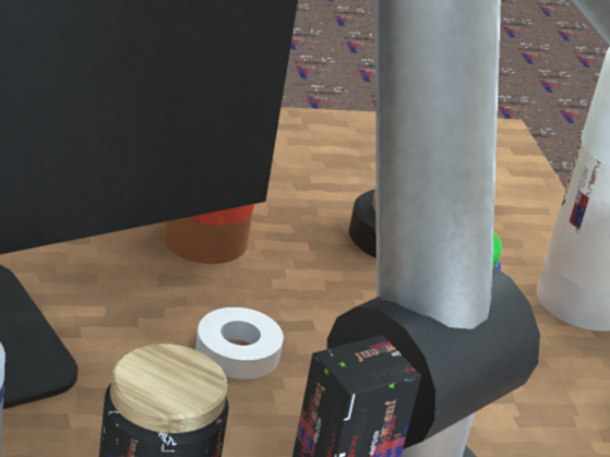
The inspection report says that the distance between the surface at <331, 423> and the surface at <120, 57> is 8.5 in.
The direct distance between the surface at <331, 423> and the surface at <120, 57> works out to 8.5 in.
